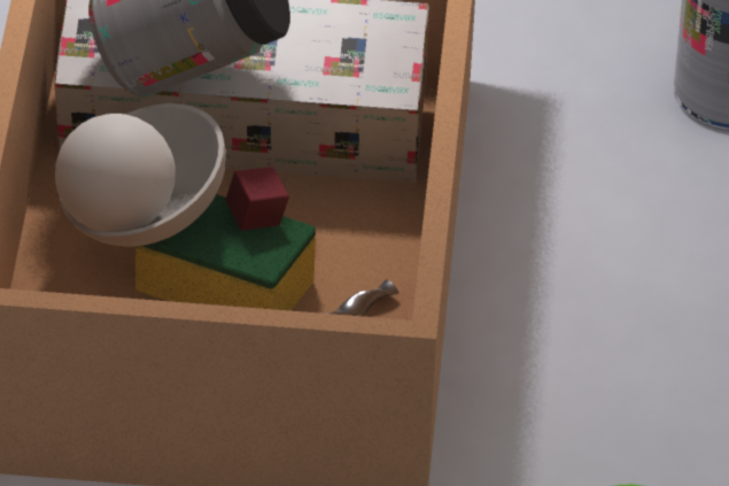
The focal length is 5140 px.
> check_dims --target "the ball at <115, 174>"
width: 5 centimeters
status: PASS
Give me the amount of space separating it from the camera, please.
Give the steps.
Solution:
Actual size = 5.0 cm (as stated)
Edges: (55, 172), (175, 172)
Apparent size = 175 − 55 = 120 px
Distance from the camera = focal length × actual size ÷ apparent size = 5140 × 5.0 ÷ 120 = 214.2 cm
